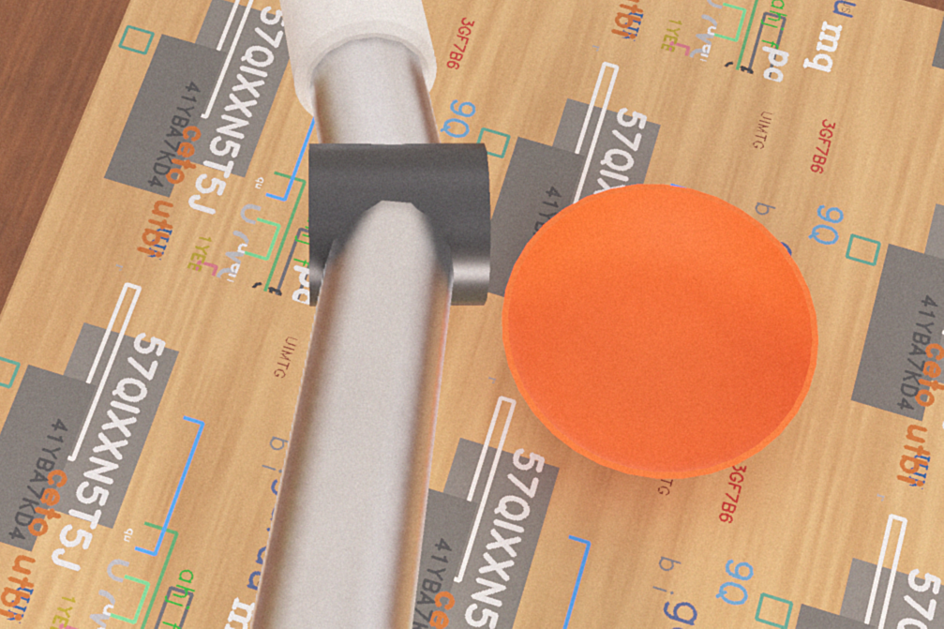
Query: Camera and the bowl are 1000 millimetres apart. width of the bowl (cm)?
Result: 14.5
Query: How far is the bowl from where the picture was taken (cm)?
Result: 100
